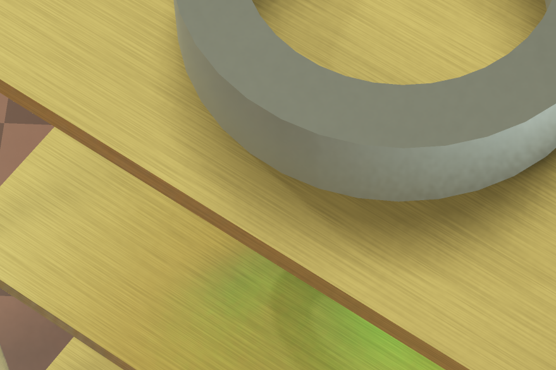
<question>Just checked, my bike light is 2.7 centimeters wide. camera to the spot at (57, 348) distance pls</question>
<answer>85.1 centimeters.</answer>
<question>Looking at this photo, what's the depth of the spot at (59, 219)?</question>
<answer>56.1 centimeters.</answer>
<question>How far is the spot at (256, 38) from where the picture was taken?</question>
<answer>39.8 centimeters.</answer>
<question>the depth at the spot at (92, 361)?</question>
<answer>68.8 centimeters.</answer>
